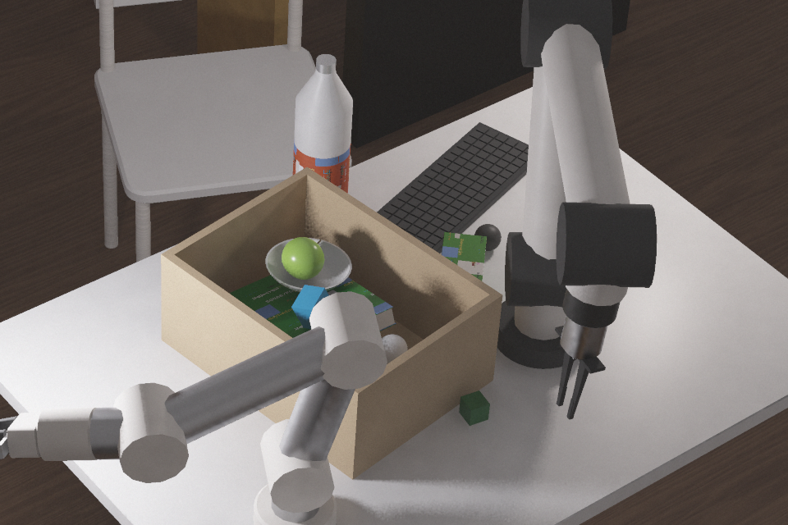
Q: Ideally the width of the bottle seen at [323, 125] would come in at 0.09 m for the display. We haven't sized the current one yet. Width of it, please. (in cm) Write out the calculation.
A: Depth ≈ 392.4 cm
Endpoints: (295, 121), (352, 124)
Size in the image = √((352 - 295)² + (124 - 121)²) = 57 px
Focal length ≈ 2570 px
Real size = depth × size in the image / focal length = 392.4 × 57 / 2570 = 8.7 cm
